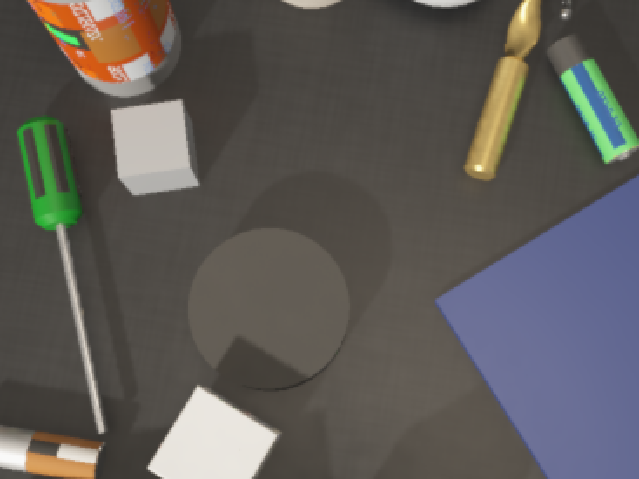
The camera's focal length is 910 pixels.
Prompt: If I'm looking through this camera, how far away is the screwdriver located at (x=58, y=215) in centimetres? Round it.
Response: 33 centimetres

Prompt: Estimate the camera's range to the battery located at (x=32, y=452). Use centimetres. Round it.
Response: 32 centimetres

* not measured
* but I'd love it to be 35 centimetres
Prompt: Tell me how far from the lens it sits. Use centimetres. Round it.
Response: 32 centimetres

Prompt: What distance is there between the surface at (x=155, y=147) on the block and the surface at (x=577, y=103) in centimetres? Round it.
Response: 16 centimetres

